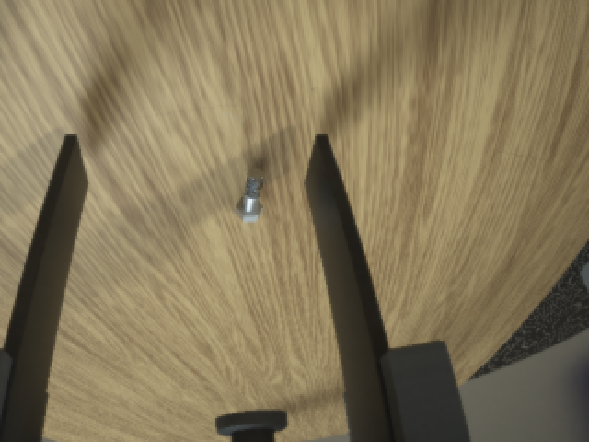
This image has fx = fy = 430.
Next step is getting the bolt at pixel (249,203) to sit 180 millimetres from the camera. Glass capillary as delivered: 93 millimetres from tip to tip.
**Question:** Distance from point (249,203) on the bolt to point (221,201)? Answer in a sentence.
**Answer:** It's about 14 millimetres.

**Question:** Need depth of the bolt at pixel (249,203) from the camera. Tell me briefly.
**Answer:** Roughly 156 millimetres.

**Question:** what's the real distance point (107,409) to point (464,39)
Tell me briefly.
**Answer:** Approximately 497 millimetres.

